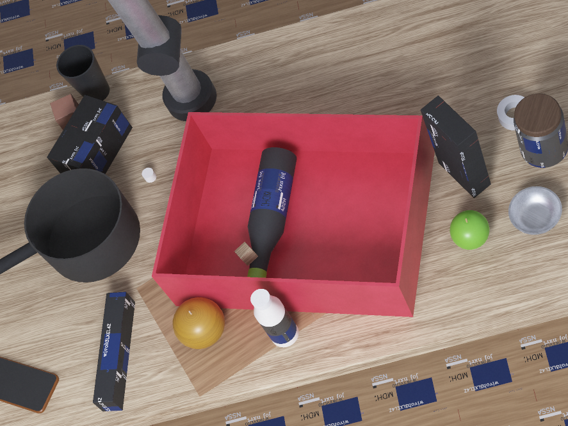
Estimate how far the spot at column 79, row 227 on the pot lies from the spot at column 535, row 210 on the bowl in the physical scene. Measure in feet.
2.6 feet.

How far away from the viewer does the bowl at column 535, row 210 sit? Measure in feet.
7.6 feet.

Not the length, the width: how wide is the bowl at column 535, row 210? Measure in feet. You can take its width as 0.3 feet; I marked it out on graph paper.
0.3 feet.

